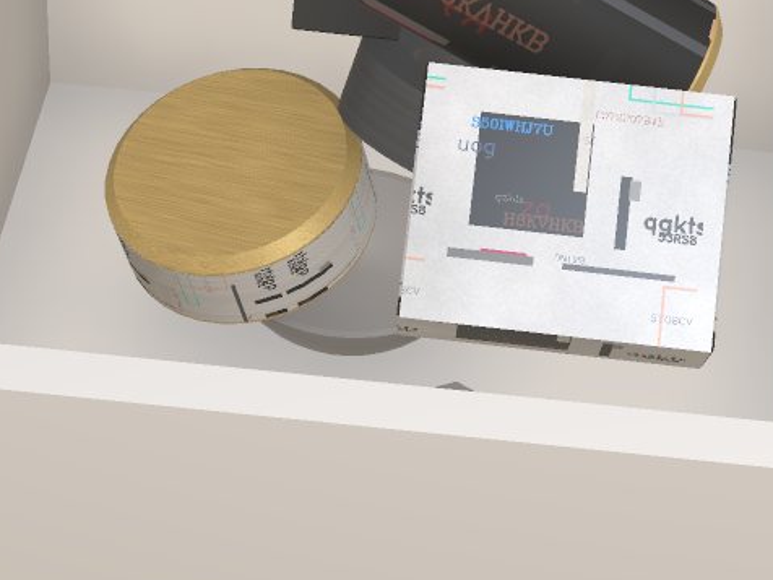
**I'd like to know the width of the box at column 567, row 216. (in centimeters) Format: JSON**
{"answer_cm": 9.1}

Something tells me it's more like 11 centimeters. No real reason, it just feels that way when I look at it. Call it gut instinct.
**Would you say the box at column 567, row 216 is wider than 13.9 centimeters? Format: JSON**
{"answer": false}

